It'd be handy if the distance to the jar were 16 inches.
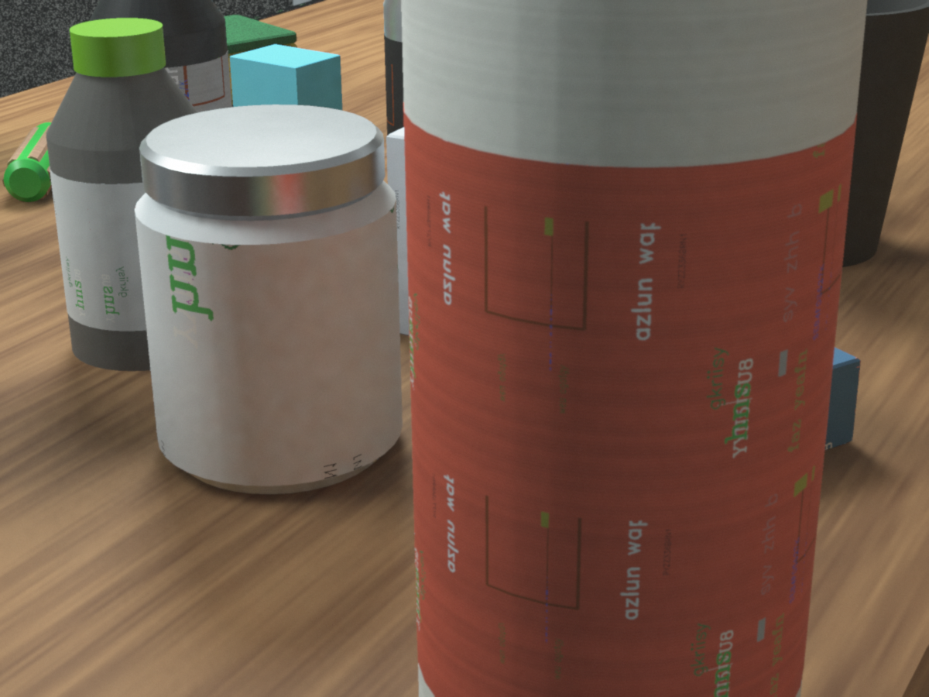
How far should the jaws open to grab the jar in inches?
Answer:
2.8 inches, roughly.
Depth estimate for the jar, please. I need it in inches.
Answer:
Looks like 16.3 inches.
